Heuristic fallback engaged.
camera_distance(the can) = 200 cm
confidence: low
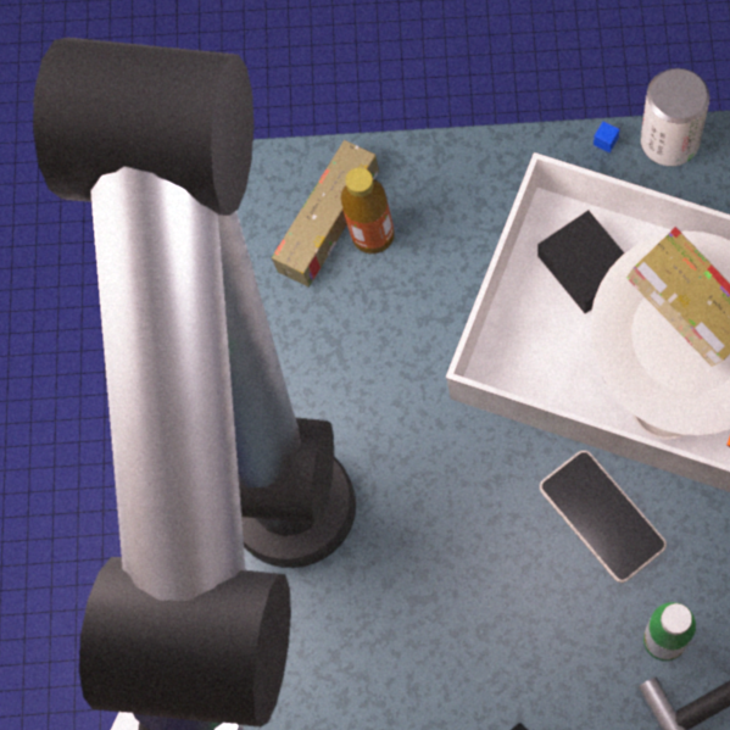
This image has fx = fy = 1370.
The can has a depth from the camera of 160 cm.
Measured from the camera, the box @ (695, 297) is 150 cm away.
